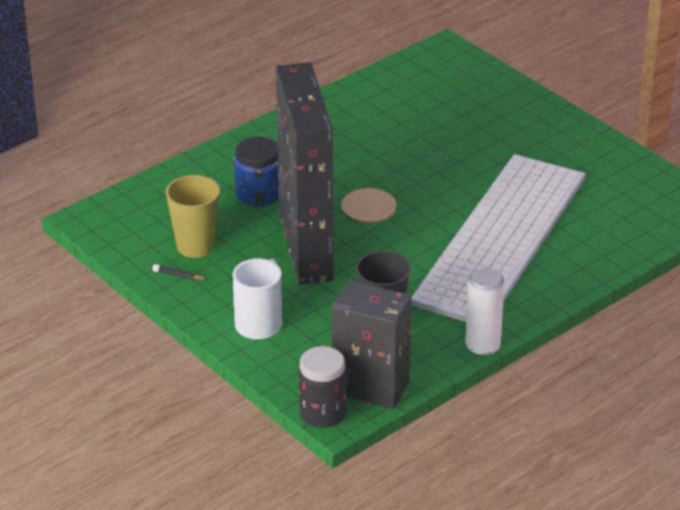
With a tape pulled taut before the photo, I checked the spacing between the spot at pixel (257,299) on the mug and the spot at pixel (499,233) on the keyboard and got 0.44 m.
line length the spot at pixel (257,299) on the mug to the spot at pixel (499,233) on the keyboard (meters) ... 0.44
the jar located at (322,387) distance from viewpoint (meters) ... 2.96
